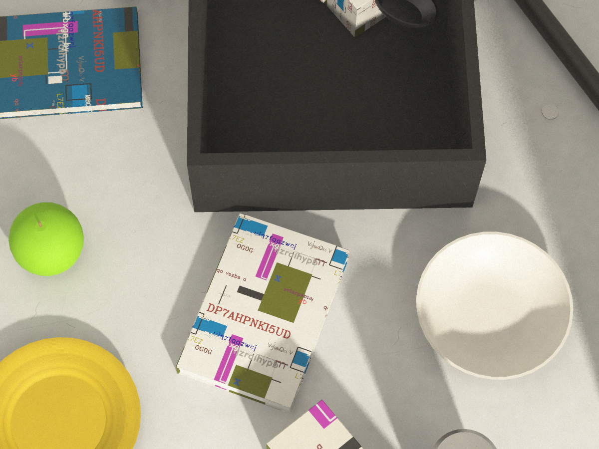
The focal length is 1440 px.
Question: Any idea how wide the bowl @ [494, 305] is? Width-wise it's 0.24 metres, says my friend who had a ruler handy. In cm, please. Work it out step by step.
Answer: Actual size = 24.0 cm (given)
No estimate is needed, so the answer is 24.0 cm.
